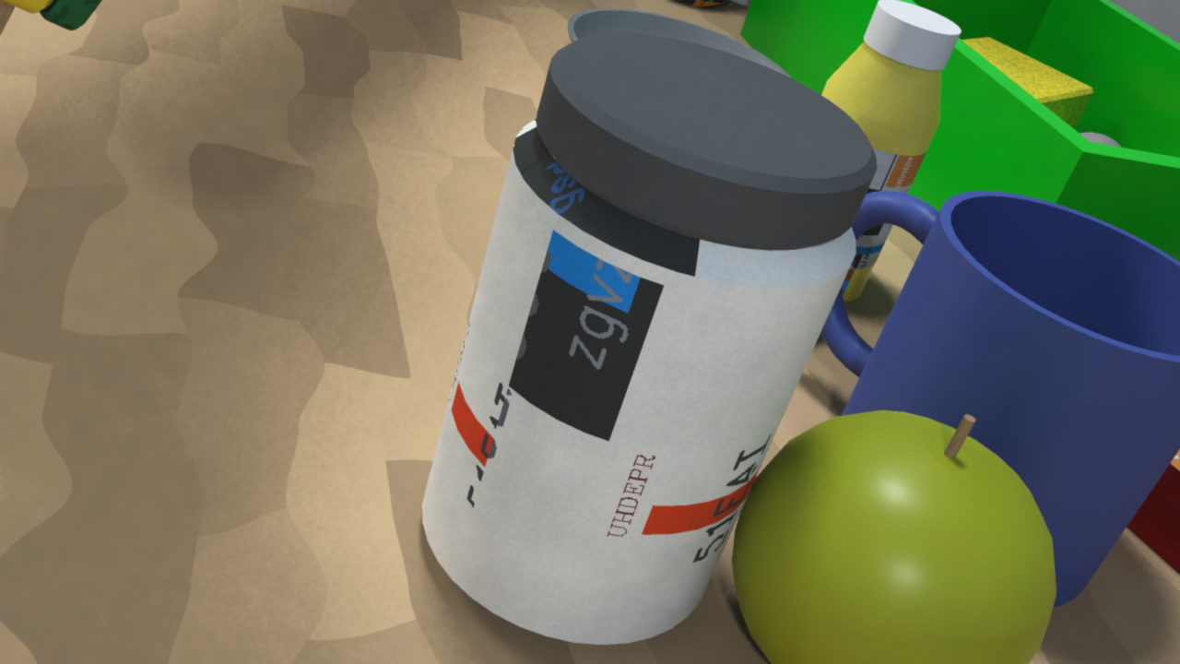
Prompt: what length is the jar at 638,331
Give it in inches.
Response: approximately 5.2 inches

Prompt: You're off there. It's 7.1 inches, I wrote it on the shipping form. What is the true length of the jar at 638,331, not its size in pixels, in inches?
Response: 7.1 inches

